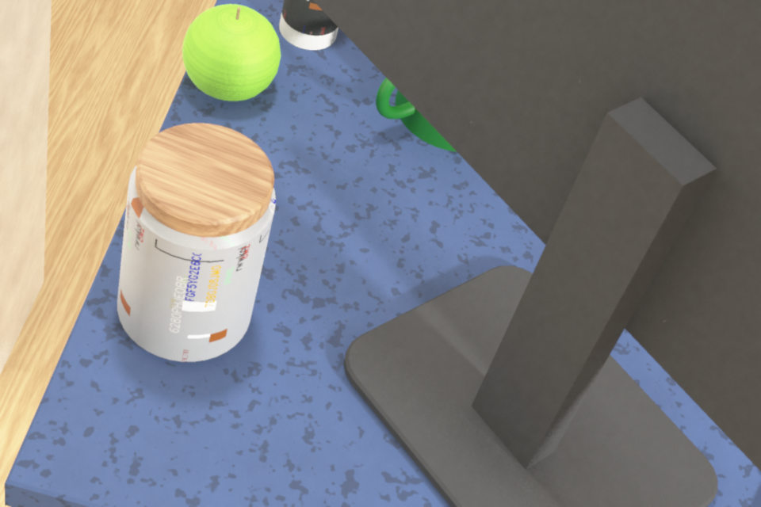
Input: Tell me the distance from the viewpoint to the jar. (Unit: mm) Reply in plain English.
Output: I'd estimate 780 mm.
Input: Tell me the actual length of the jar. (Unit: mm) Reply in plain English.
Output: Probably 154 mm.
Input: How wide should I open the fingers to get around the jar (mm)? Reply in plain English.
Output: It's about 84 mm across.
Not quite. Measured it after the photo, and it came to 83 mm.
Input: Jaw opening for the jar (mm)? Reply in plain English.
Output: The answer is 83 mm.
